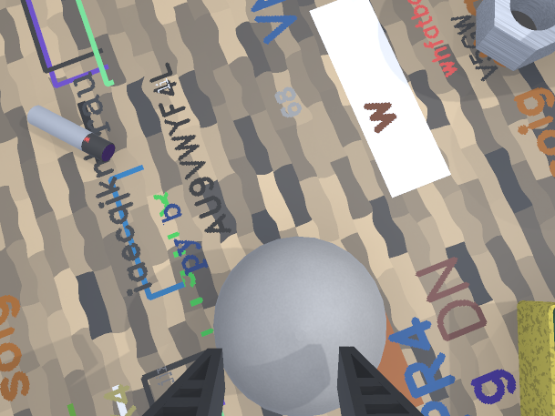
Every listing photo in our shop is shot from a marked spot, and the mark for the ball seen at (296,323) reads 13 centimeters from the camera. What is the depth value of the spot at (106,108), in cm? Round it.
It's 22 centimeters away.

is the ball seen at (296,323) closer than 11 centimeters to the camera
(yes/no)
no

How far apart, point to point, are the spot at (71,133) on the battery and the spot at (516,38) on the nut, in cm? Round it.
I get 22 centimeters.

